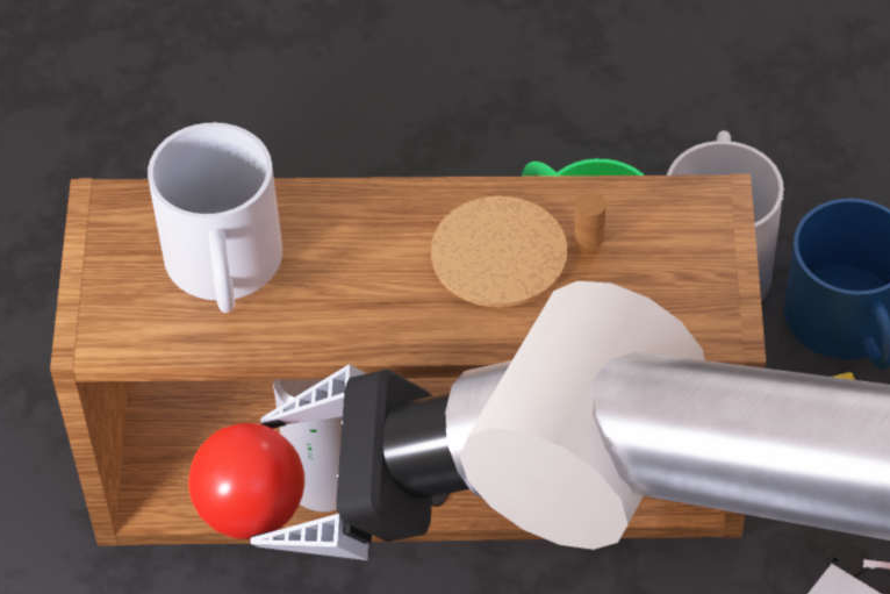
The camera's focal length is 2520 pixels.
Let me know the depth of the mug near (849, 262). 1.92 m.
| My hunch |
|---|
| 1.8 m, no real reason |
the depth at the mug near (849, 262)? 1.92 m.
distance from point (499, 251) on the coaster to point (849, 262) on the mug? 0.37 m.
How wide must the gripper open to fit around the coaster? 0.09 m.
